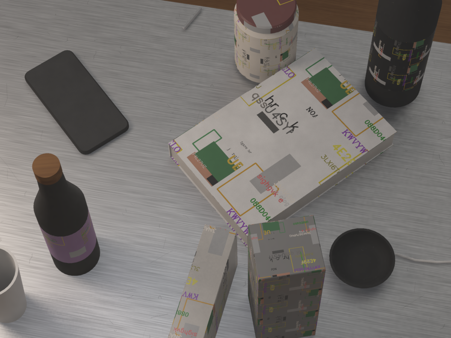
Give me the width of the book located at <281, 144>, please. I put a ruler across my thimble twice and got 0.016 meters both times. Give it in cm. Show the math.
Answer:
Depth ≈ 138.9 cm
Opposite edges: (246, 92), (320, 196)
Size in the image = √((320 - 246)² + (196 - 92)²) = 128 px
Focal length ≈ 1060 px
Actual size = depth × size in the image / focal length = 138.9 × 128 / 1060 = 16.8 cm
